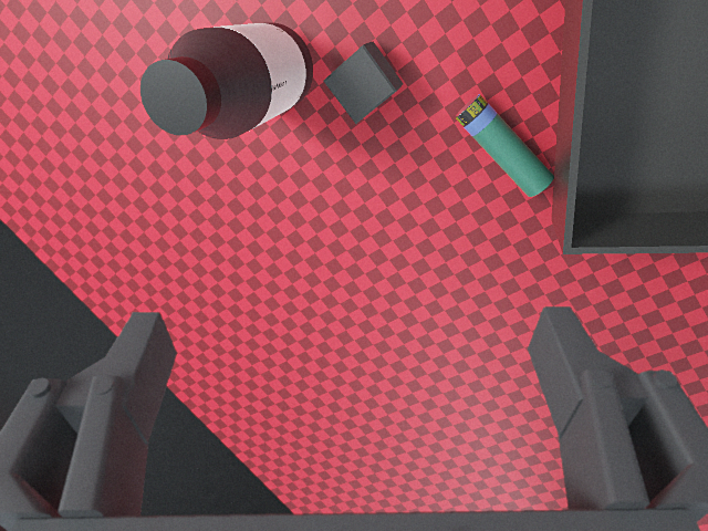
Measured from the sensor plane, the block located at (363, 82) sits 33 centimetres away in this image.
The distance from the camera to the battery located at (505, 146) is 34 centimetres.
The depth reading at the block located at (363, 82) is 33 centimetres.
